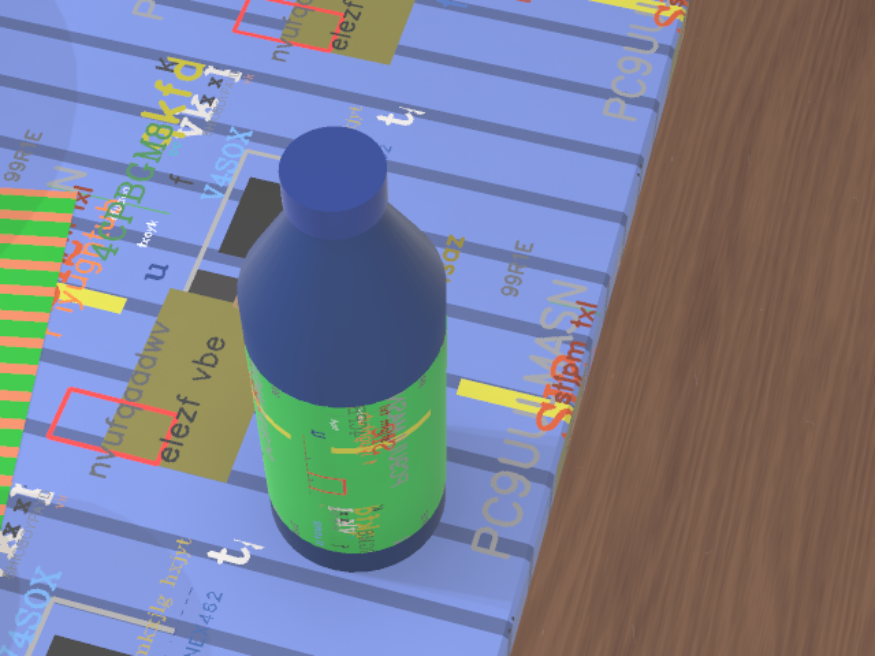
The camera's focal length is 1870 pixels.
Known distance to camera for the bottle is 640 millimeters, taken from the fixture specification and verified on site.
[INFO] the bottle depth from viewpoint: 640 millimeters
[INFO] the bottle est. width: 72 millimeters
